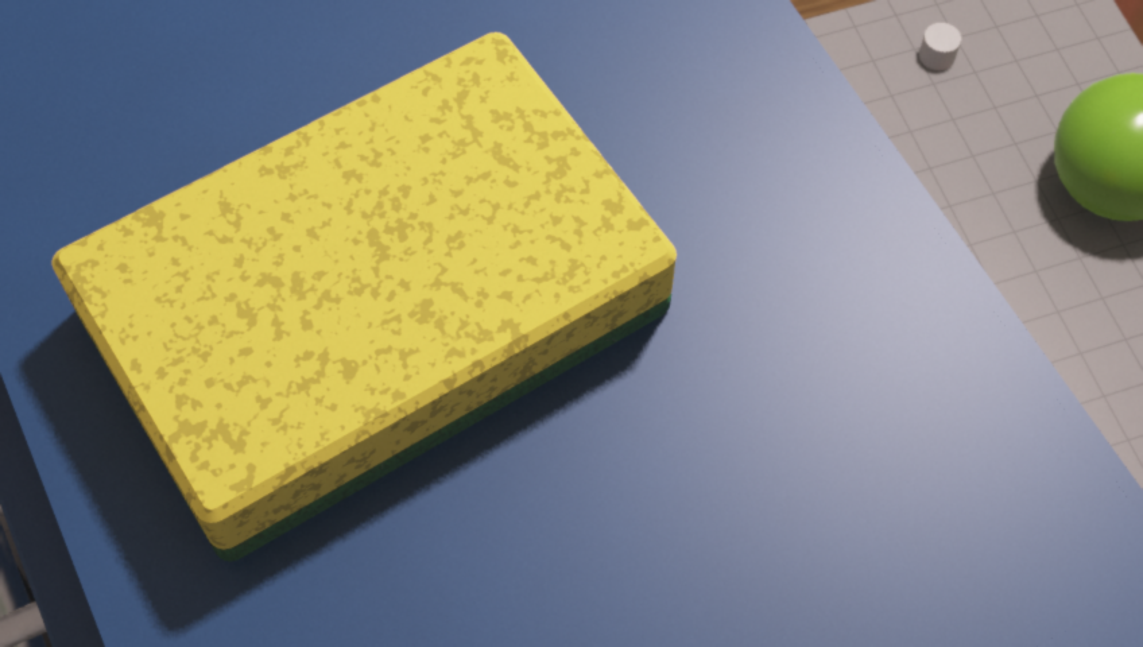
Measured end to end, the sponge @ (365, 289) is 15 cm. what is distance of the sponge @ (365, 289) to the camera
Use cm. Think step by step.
Actual size ≈ 15.0 cm, as given
Edges: (135, 412), (595, 147)
Size in the image = √((595 − 135)² + (412 − 147)²) = 531 px
Focal length ≈ 1660 px
Distance from the camera = focal length × actual size ÷ size in the image = 1660 × 15.0 ÷ 531 = 46.9 cm
